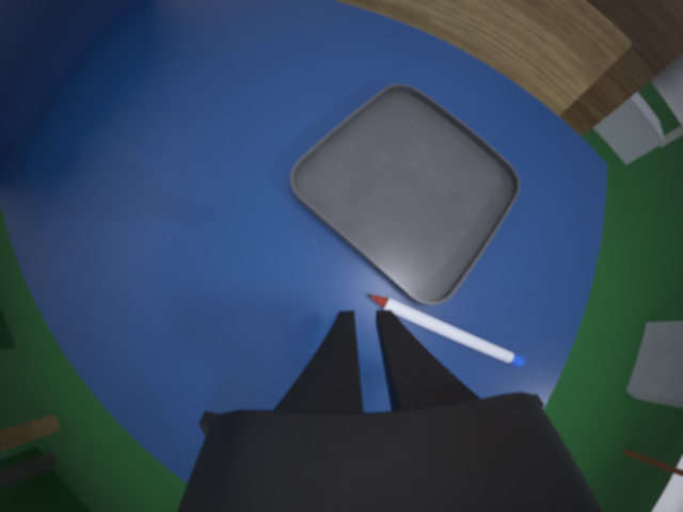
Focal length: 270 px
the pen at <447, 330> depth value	18 cm
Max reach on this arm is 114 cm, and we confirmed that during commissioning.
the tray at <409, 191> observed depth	20 cm
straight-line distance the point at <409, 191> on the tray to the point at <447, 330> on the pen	11 cm
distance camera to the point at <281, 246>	20 cm
